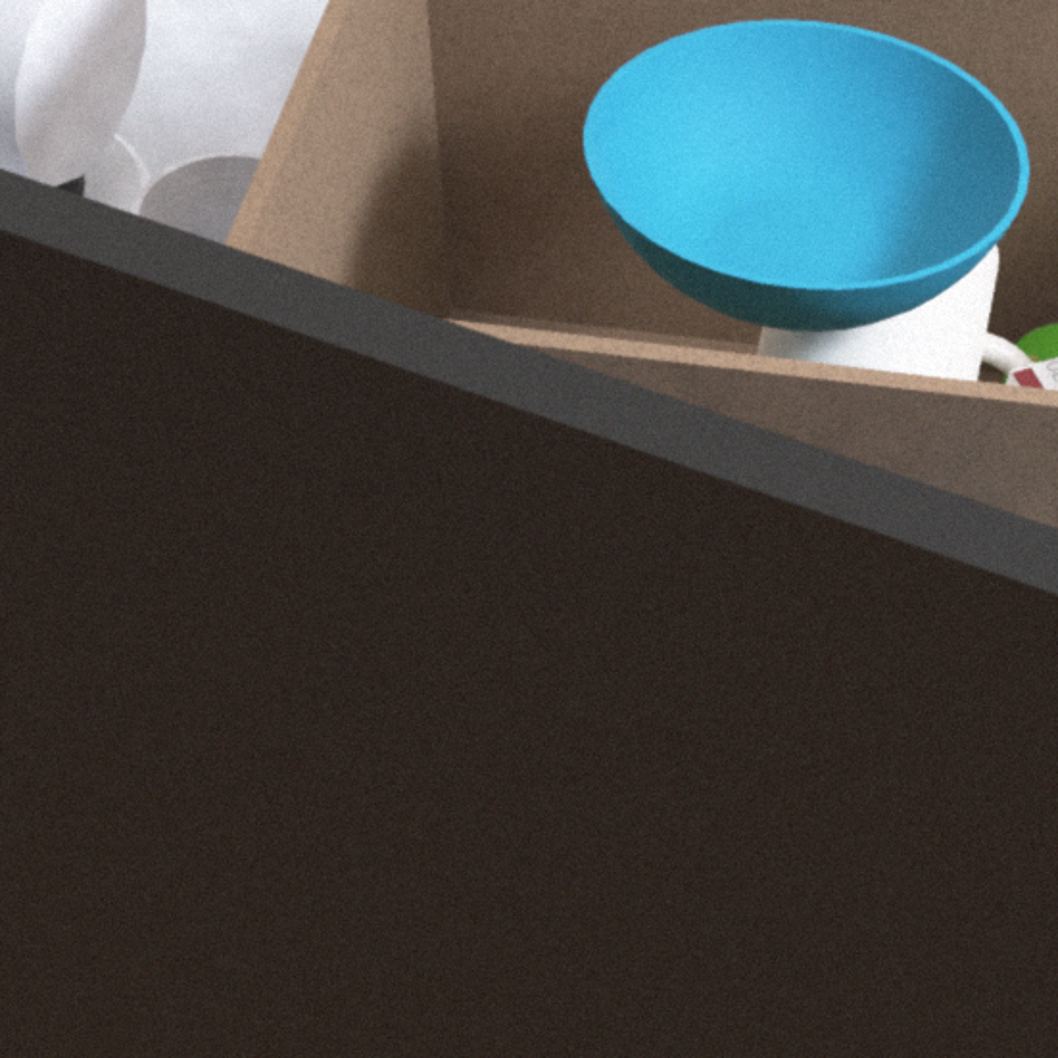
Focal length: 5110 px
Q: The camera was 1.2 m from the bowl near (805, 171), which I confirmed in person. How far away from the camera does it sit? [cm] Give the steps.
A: Depth = 120.0 cm (given)
Answer: 120.0 cm
